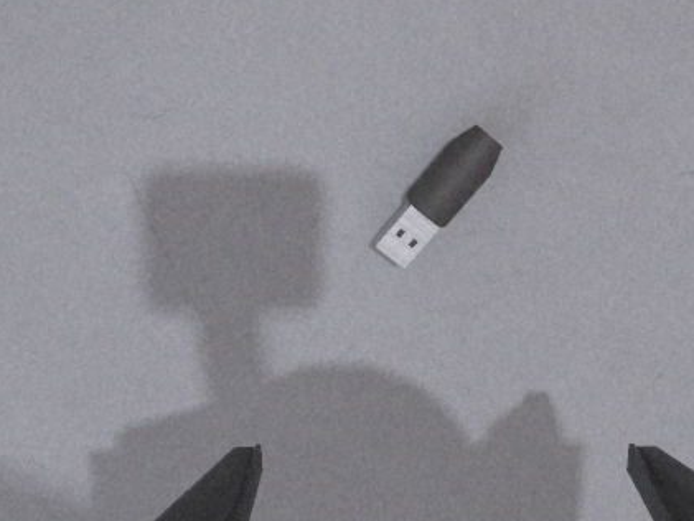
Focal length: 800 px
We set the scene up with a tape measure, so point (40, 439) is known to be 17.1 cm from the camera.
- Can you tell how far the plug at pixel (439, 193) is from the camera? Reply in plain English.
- It's 14.5 cm away.
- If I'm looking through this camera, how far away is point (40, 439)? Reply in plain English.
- The camera is 17.1 cm from point (40, 439).
